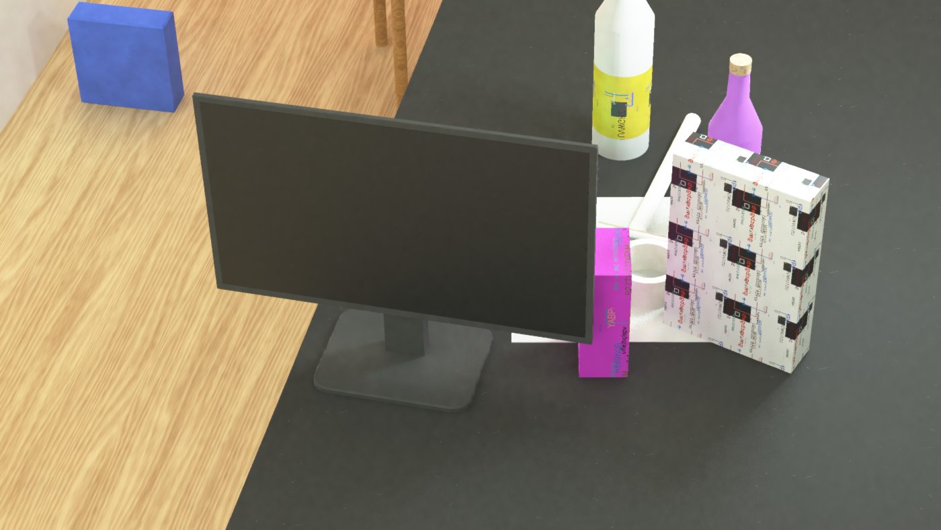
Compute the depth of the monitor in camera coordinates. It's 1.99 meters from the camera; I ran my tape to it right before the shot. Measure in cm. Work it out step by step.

Depth = 199.0 cm (given)
So the depth is 199.0 cm.
